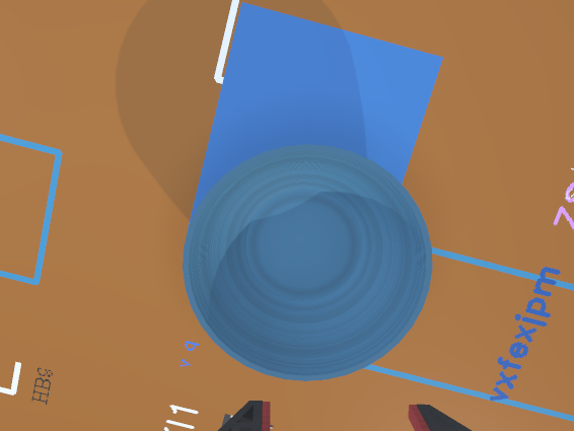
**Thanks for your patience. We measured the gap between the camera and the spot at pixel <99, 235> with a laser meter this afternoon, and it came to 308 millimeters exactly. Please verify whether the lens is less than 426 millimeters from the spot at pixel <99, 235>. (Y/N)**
Y.

